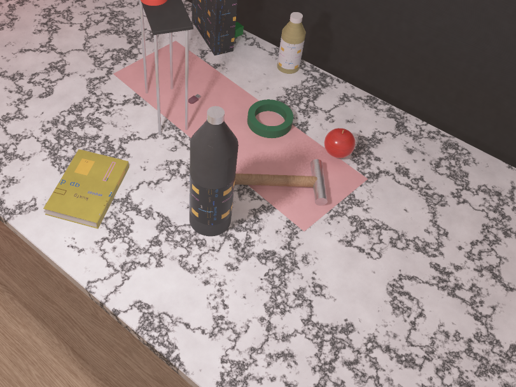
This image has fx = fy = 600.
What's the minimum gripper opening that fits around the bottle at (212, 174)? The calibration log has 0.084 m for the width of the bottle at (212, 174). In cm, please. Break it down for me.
Physical span = 8.4 cm, as given
There's nothing to calculate: the width is 8.4 cm.
